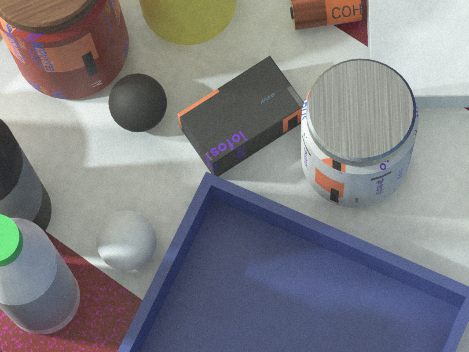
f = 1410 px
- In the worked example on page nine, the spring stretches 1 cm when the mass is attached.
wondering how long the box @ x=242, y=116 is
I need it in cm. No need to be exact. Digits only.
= 8
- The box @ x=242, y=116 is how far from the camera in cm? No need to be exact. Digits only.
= 101
